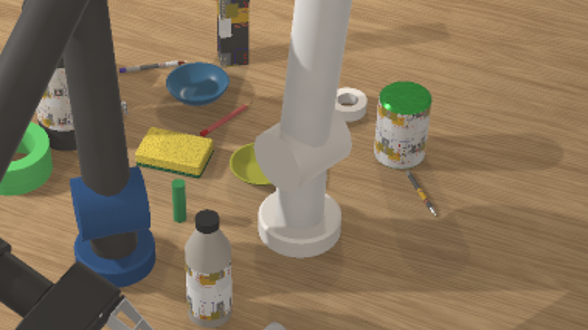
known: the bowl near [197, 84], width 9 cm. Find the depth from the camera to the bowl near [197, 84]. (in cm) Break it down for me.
Real size = 9.0 cm, as given
Edge pixels: (166, 84), (227, 84)
Size in the image = 227 - 166 = 61 px
Focal length ≈ 1300 px
Distance = focal length * real size / size in the image = 1300 * 9.0 / 61 = 191.8 cm
